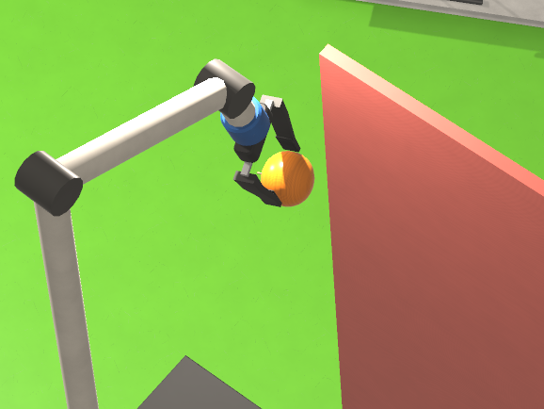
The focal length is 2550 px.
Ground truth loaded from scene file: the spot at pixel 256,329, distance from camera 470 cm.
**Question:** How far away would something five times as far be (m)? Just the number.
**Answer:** 23.5

